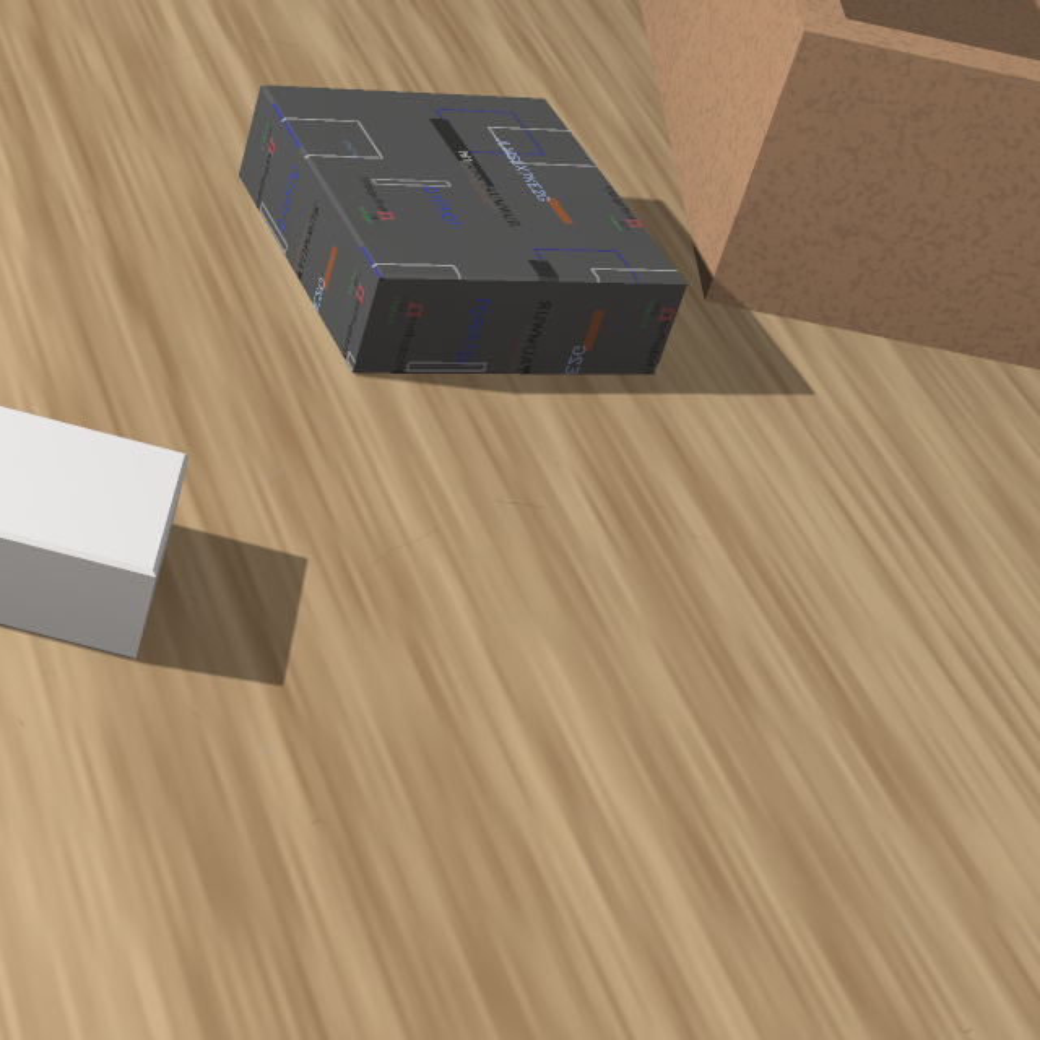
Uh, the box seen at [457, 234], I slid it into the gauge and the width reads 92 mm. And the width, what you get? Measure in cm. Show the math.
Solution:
Actual span = 9.2 cm (your figure)
No estimate is needed, so the answer is 9.2 cm.
